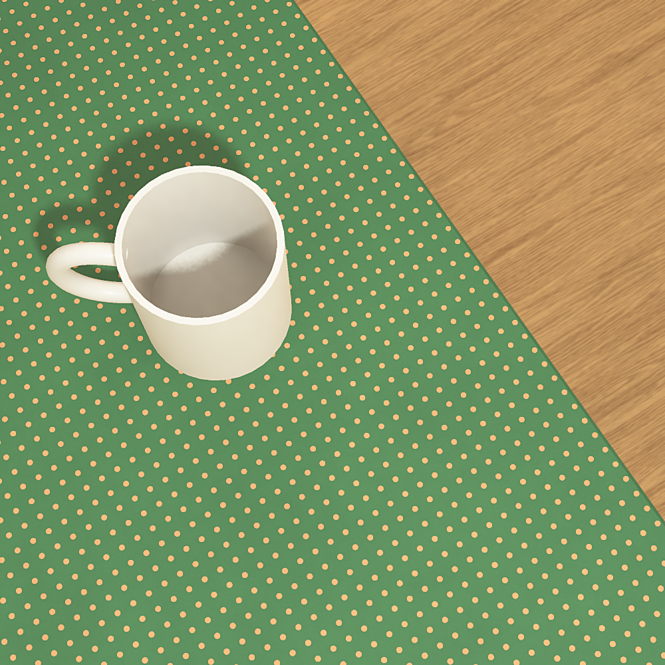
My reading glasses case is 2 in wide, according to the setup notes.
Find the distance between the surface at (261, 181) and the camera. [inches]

It's about 26.6 in away.

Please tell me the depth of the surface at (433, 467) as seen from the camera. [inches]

24.9 in, roughly.

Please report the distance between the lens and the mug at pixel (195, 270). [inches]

25.9 in or so.

